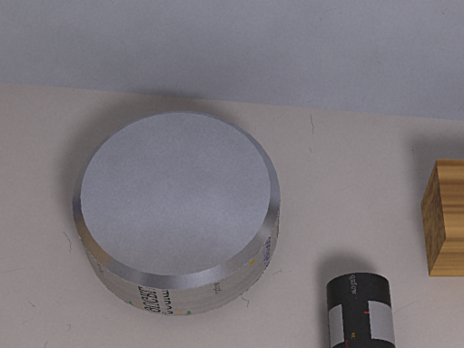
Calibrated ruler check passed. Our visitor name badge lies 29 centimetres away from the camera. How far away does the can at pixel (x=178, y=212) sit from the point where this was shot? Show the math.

Physical span ≈ 8.3 cm
Endpoints: (73, 213), (279, 213)
Span in pixels = 279 - 73 = 206 px
Focal length ≈ 830 px
Depth = focal length * physical span / span in pixels = 830 * 8.3 / 206 = 33.4 cm
